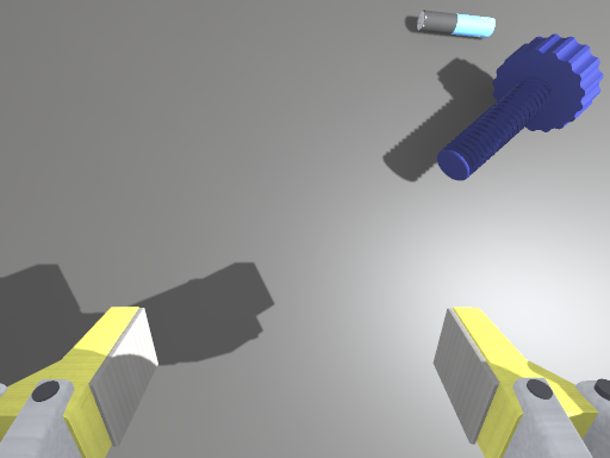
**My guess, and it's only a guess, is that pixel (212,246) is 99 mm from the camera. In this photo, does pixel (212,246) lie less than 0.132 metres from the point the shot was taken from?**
no

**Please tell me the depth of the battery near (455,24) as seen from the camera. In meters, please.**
around 0.193 metres

